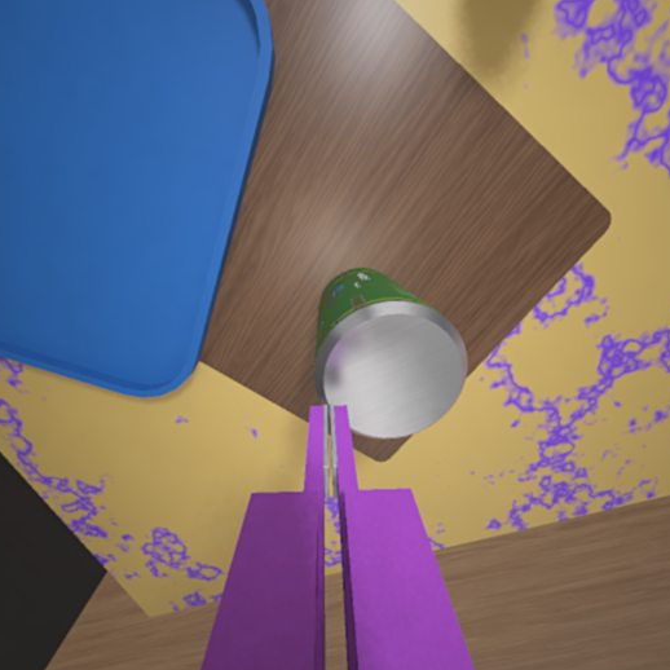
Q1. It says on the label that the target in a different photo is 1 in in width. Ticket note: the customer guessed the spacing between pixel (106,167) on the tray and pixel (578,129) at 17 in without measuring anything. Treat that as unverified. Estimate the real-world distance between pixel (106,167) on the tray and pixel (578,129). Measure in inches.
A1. They're about 12.5 in apart.

